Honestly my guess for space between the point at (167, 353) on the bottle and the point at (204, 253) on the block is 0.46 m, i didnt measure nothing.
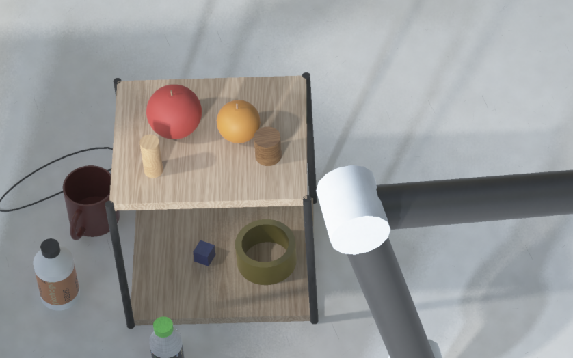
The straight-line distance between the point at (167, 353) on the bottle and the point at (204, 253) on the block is 0.24 m.
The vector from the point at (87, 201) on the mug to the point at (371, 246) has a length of 0.89 m.
